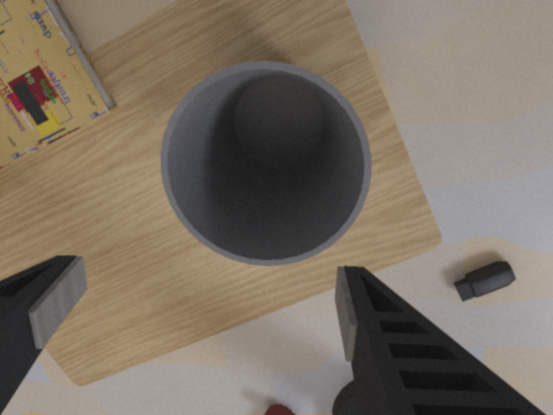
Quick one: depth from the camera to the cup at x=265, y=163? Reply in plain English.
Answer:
305 mm.
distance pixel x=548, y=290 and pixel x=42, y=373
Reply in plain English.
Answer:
I'd say 397 mm.
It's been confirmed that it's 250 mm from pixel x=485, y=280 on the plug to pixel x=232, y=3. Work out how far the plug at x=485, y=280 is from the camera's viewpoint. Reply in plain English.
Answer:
That's 332 mm.
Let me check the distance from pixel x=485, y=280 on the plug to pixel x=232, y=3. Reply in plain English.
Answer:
250 mm, going by the figure you gave.
